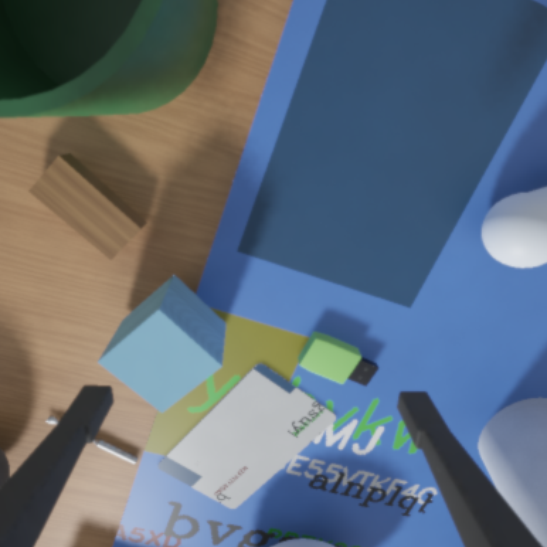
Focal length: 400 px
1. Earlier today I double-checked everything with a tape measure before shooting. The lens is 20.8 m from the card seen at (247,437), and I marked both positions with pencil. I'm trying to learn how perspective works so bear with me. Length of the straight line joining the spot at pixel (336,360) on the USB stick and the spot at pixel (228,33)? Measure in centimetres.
14.1 cm
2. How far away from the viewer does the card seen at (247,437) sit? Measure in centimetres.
Roughly 20.8 cm. The 20.8 m figure must have the wrong number or unit.
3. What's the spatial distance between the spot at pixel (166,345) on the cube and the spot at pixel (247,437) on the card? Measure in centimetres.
8.9 cm
